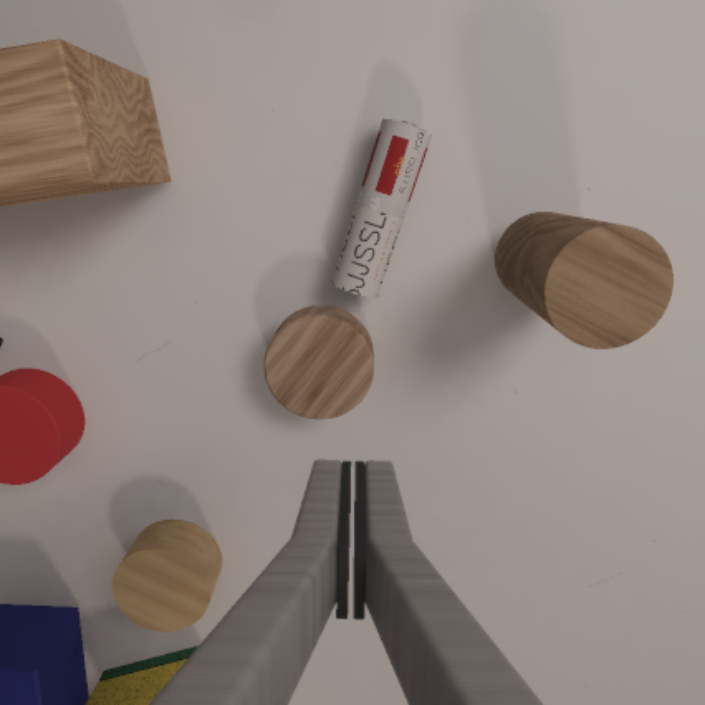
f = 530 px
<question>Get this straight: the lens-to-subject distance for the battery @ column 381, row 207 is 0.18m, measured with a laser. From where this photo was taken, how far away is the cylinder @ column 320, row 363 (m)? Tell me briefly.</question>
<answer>The distance between the lens and the cylinder @ column 320, row 363 is 0.2m.</answer>
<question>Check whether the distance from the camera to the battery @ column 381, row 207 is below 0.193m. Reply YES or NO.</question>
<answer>YES</answer>
